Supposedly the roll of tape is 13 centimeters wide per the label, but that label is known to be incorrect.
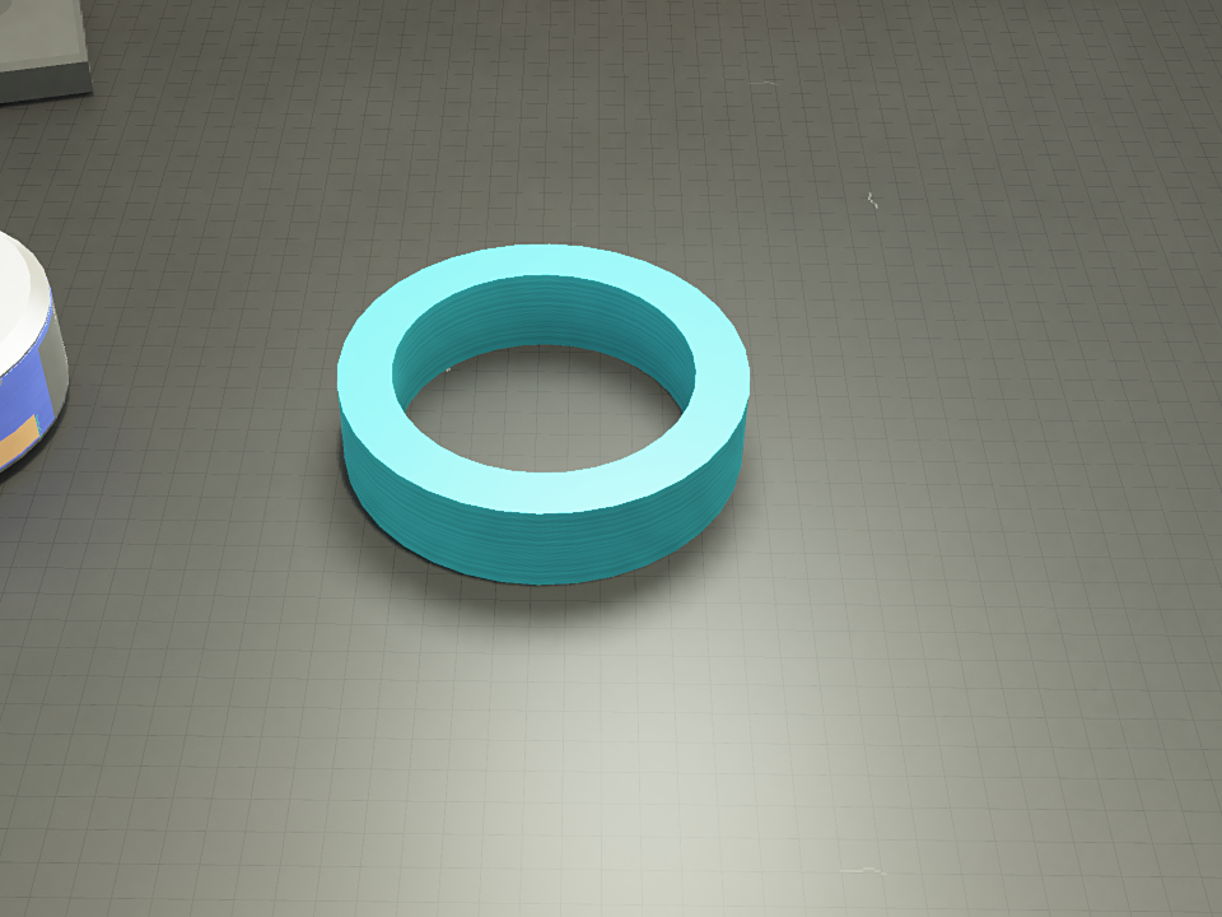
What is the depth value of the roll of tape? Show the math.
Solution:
Physical size ≈ 9.9 cm
Edges: (340, 414), (746, 414)
Size in the image = 746 - 340 = 406 px
Focal length ≈ 1820 px
Distance from the camera = focal length × physical size / size in the image = 1820 × 9.9 / 406 = 44.4 cm
